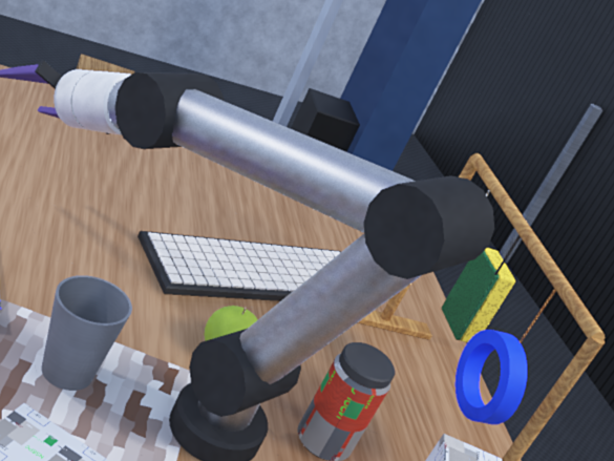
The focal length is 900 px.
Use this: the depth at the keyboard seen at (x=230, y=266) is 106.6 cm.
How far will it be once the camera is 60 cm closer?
46.6 cm
